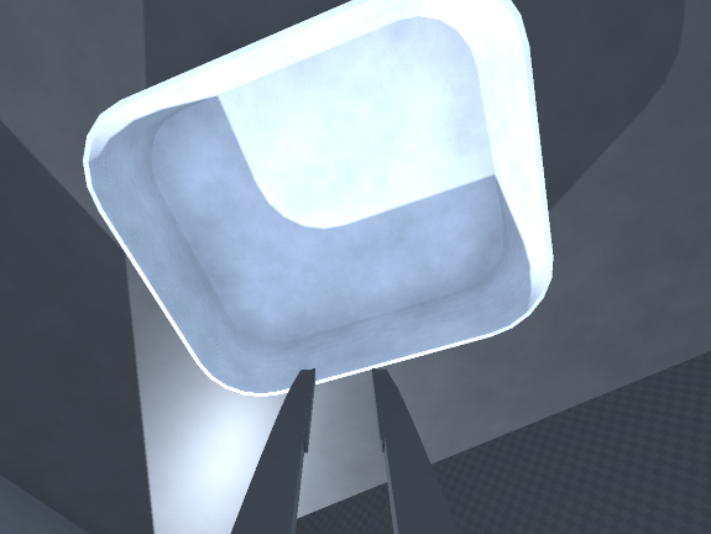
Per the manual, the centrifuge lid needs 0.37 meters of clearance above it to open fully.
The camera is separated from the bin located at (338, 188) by 0.328 meters.
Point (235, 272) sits 0.359 meters from the camera.
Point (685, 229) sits 0.355 meters from the camera.
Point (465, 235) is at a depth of 0.349 meters.
